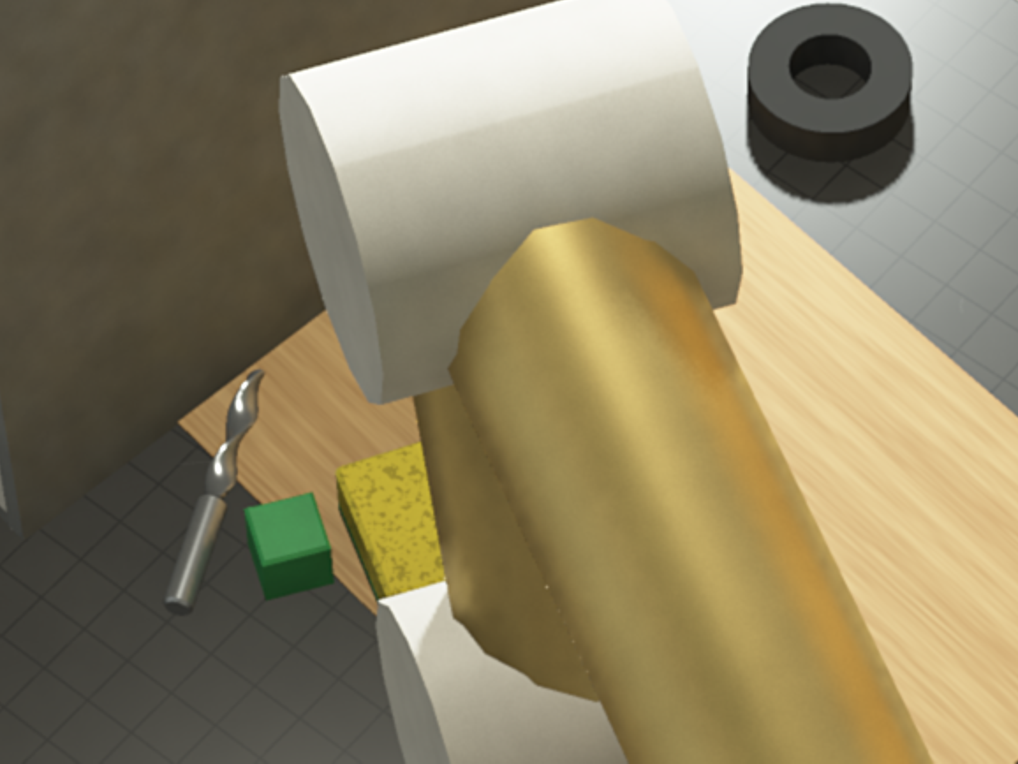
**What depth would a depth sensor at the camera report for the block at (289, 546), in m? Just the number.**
1.85

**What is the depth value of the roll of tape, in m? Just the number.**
1.97

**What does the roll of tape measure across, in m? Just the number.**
0.06

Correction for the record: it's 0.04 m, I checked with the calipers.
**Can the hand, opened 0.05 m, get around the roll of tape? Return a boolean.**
True

